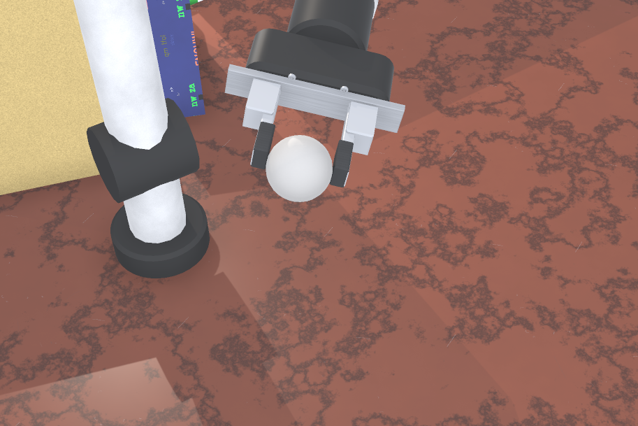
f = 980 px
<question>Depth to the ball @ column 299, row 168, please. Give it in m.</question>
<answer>0.564m</answer>
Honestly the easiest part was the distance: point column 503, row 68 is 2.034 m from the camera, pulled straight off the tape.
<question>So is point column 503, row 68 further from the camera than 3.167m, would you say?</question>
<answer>no</answer>
